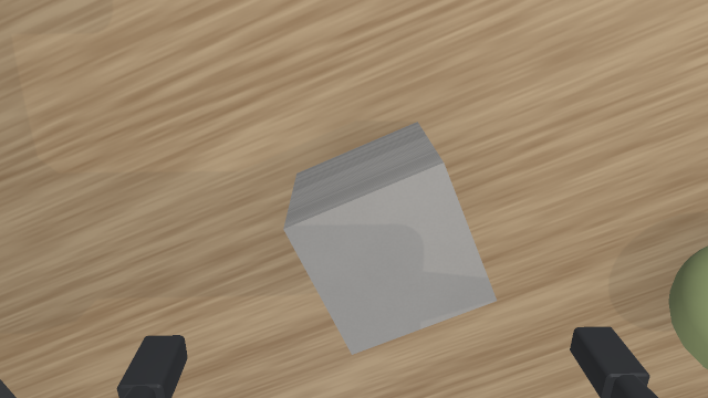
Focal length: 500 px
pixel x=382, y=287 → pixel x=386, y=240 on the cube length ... 1.6 cm
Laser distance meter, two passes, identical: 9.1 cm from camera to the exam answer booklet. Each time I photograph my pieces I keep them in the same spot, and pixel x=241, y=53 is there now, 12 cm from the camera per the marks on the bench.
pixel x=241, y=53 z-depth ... 12 cm
